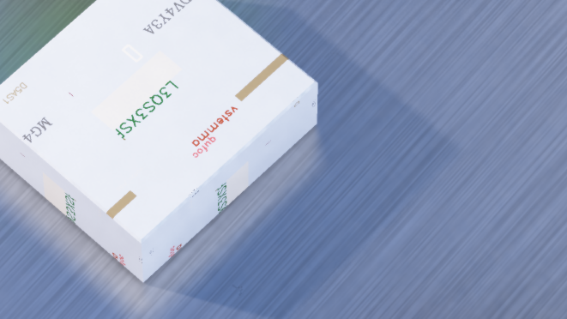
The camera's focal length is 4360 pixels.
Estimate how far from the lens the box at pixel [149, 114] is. 4.6 ft
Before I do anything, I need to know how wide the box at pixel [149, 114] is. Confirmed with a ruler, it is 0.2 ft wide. 0.2 ft
